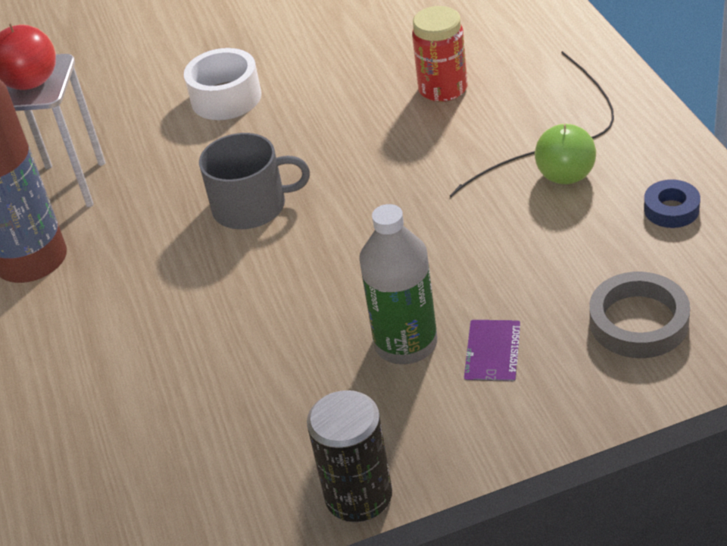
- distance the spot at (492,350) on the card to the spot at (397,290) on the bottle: 14 centimeters
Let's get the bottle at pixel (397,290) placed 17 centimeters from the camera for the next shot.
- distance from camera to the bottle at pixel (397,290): 131 centimeters
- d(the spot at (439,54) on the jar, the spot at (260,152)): 26 centimeters
